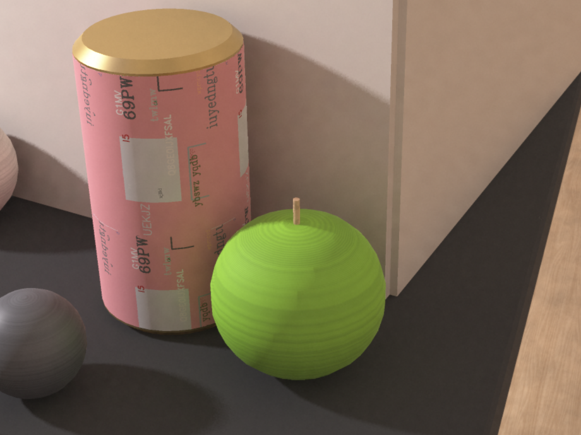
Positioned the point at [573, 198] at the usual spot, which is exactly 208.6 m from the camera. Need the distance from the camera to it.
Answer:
I think there's been a mix-up: it looks like 208.6 cm, not 208.6 m.
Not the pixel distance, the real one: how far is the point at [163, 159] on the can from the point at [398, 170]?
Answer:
My estimate is 9.9 cm.
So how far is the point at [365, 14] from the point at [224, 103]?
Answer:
6.3 cm
